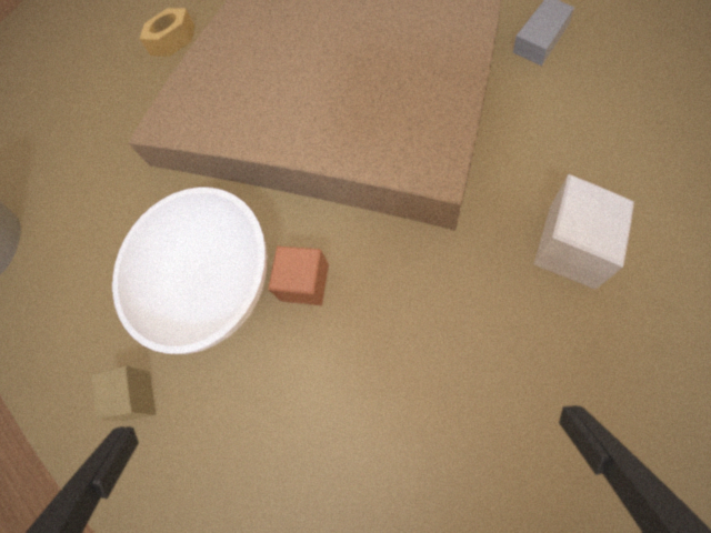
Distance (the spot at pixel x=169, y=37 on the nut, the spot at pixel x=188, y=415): 27 centimetres
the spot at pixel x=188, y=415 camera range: 19 centimetres
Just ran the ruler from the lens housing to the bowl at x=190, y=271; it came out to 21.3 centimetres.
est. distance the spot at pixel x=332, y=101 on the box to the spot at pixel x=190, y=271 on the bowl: 11.6 centimetres
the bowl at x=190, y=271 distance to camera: 21.3 centimetres
